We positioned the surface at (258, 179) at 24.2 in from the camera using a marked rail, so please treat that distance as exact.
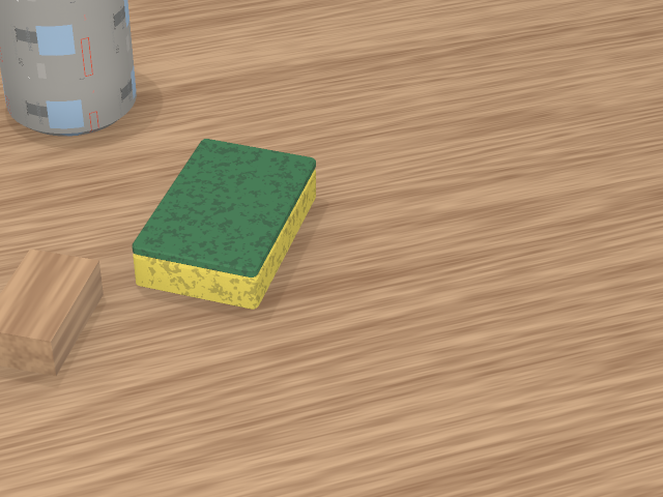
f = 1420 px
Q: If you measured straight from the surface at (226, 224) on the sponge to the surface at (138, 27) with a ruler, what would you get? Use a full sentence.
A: The surface at (226, 224) on the sponge and the surface at (138, 27) are 8.3 in apart.
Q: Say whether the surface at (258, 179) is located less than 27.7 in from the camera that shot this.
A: Yes.
